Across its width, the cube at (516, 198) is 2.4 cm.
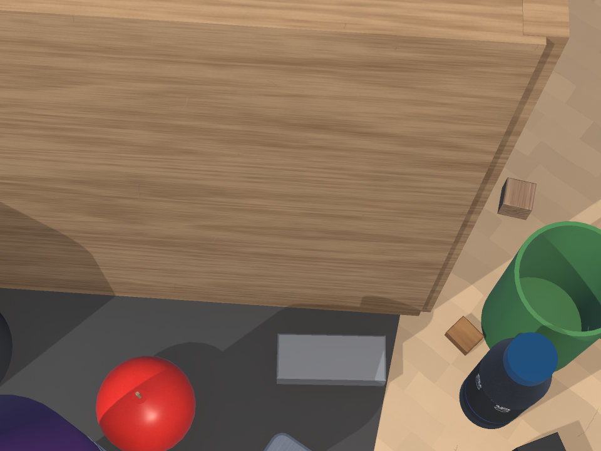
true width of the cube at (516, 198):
2.4 cm
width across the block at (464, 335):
2.1 cm
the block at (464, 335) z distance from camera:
69.4 cm
